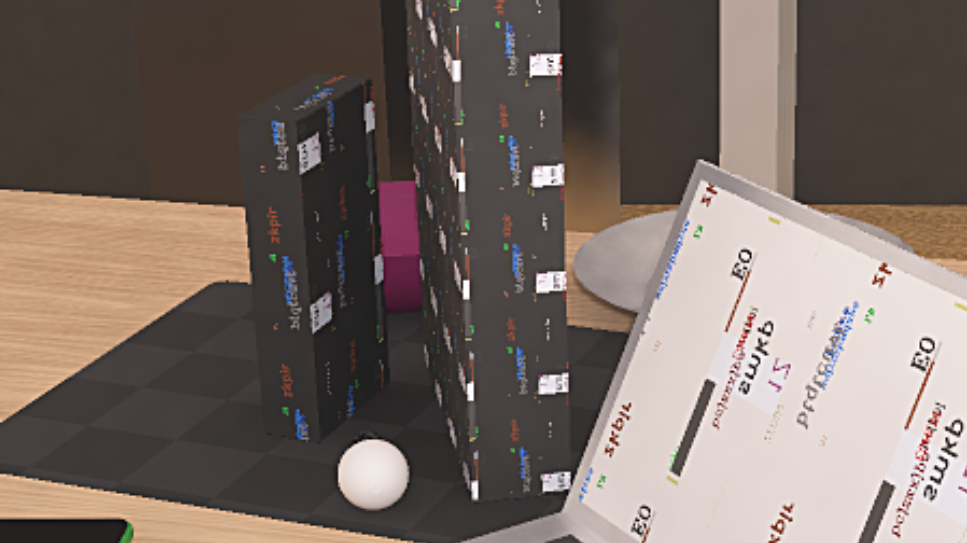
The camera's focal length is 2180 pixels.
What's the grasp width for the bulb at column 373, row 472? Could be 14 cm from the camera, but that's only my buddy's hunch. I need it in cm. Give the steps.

Depth: about 114.6 cm
Edges: (343, 455), (401, 492)
Size in the image = sqrt((401 - 343)^2 + (492 - 455)^2) = 69 px
Real size = depth * size in the image / focal length = 114.6 * 69 / 2180 = 3.6 cm
